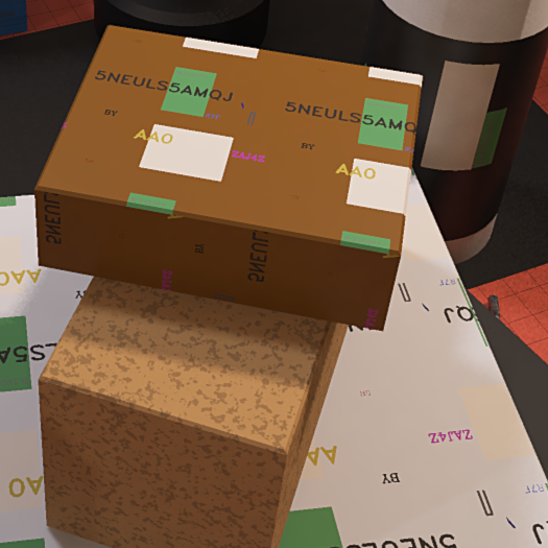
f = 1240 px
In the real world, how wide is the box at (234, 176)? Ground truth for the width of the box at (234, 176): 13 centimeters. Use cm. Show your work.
Real size ≈ 13.0 cm (from the question)
So the width is 13.0 cm.
